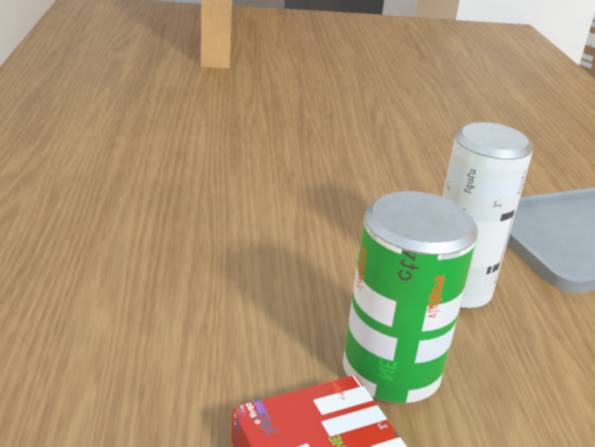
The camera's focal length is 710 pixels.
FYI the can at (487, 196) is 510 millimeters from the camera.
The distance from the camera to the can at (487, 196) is 510 millimeters.
